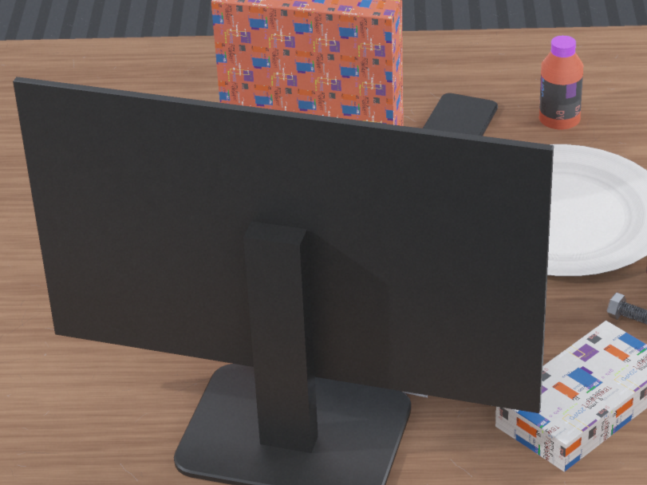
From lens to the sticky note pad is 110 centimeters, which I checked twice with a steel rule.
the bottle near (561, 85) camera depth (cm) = 228
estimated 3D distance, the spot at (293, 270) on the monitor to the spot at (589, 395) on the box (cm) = 36
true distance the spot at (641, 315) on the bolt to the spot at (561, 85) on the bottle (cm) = 39
